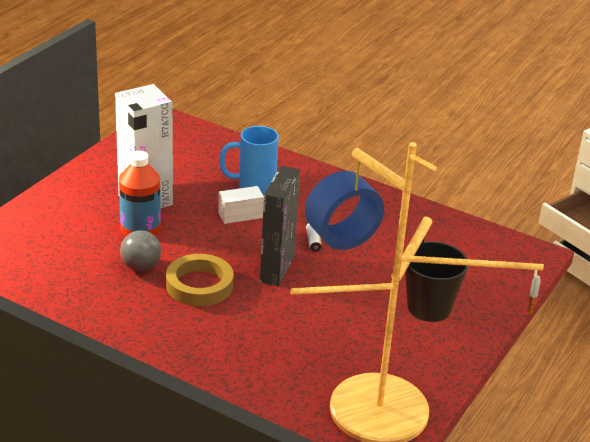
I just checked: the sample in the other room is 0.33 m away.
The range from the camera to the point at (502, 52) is 4.78 m.
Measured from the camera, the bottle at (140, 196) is 2.02 m away.
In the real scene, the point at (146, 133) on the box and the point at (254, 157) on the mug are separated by 0.21 m, point to point.
